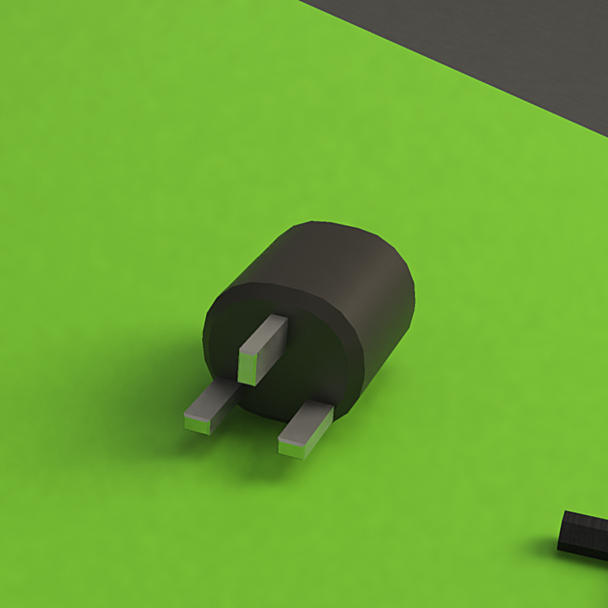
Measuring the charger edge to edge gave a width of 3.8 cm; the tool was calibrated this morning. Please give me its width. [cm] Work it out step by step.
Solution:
Actual size = 3.8 cm (your figure)
No estimate is needed, so the answer is 3.8 cm.
